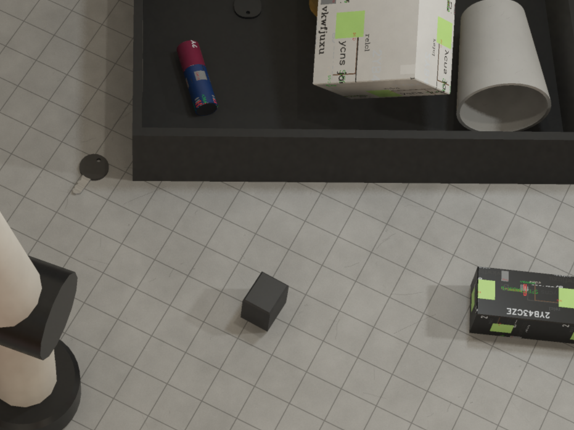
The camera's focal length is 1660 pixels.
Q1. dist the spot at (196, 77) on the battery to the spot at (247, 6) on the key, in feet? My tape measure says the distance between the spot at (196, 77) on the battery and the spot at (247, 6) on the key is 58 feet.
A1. I think there's been a mix-up: it looks like 0.4 feet, not 58 feet.

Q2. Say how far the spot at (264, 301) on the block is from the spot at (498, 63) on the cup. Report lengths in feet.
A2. 1 foot.

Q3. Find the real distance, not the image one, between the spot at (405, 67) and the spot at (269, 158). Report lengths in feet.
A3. 0.5 feet.

